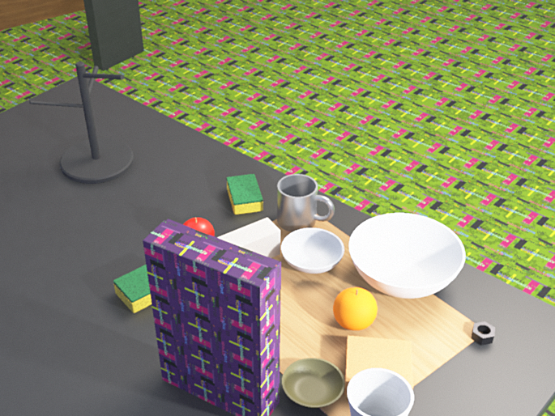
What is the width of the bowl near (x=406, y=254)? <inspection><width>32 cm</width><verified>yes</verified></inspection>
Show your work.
Physical size = 32.0 cm (as stated)
No estimate is needed, so the answer is 32.0 cm.
